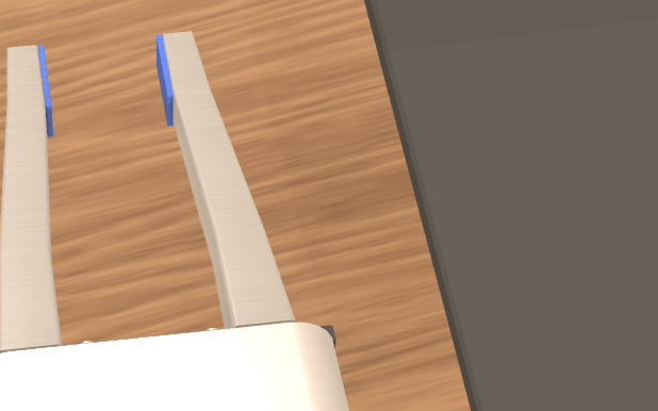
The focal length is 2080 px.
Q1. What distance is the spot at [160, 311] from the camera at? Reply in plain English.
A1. 1512 millimeters or so.

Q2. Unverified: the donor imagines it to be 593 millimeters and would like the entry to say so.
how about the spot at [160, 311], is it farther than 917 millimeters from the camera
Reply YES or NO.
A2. YES.

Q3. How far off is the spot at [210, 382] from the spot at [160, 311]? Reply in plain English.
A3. I get 972 millimeters.

